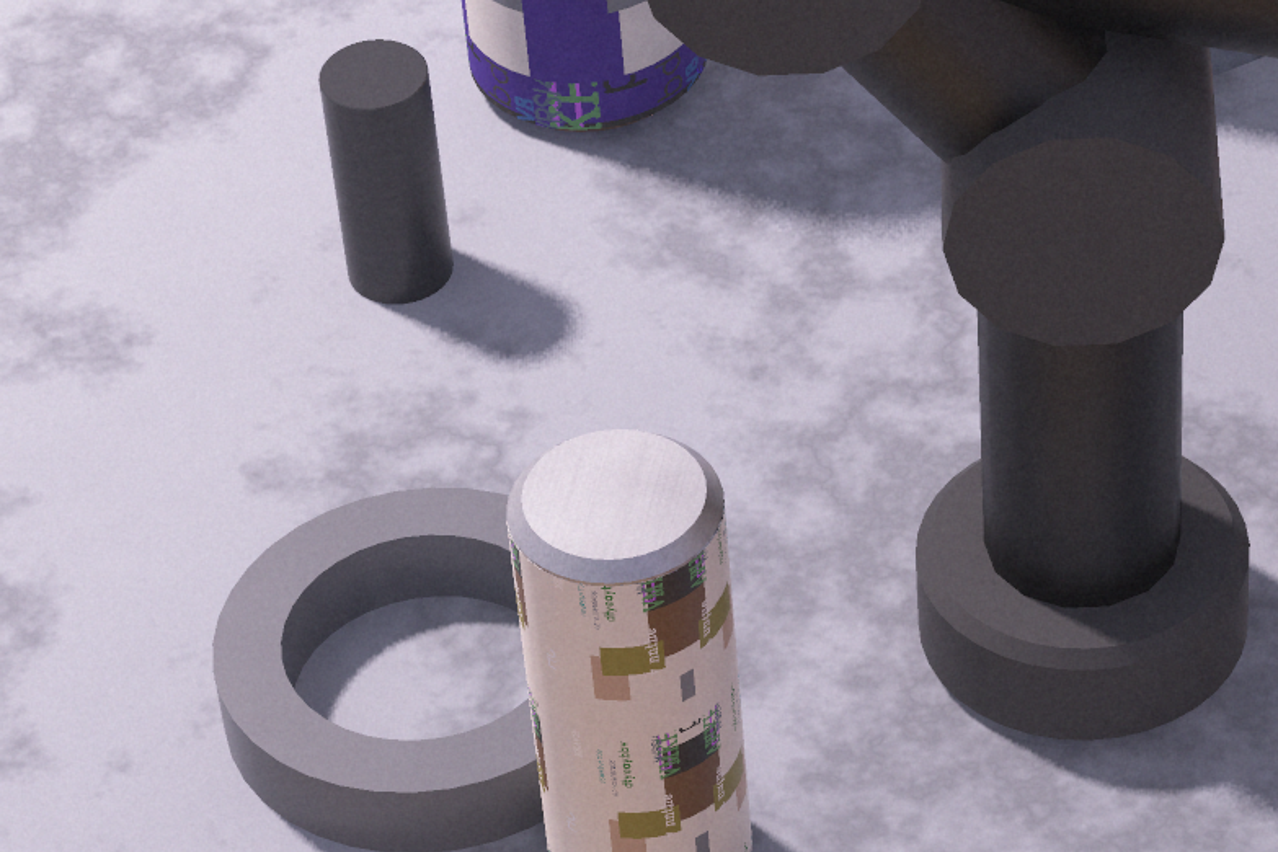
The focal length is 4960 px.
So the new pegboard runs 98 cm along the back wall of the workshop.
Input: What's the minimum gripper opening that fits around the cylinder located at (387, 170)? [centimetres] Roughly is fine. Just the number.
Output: 3
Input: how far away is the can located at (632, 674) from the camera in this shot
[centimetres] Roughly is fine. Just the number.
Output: 121
